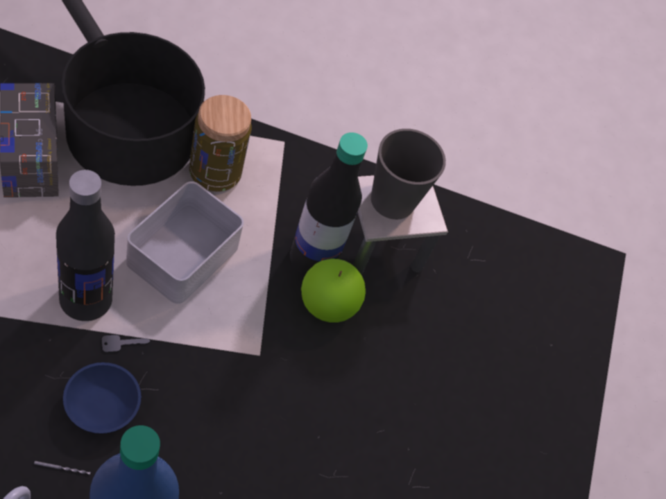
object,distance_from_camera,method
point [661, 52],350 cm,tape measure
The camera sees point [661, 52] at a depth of 350 cm.
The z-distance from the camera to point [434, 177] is 147 cm.
